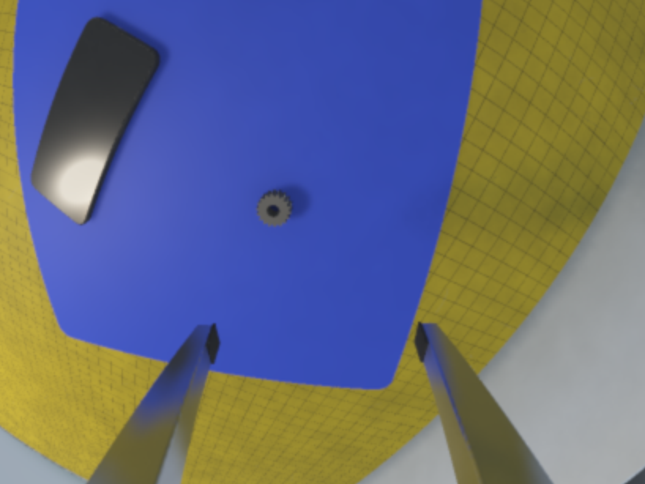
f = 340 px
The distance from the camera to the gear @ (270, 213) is 9 inches.
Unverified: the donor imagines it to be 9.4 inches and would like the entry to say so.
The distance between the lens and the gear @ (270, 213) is 9 inches.
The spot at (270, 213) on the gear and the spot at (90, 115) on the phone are 6.2 inches apart.
